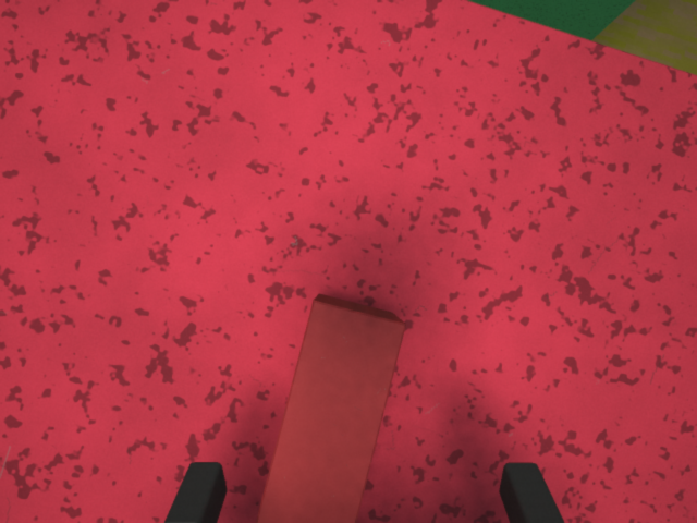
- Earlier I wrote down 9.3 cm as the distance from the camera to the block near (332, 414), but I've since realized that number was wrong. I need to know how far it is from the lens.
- approximately 13.7 cm
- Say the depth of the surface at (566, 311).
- approximately 17.9 cm
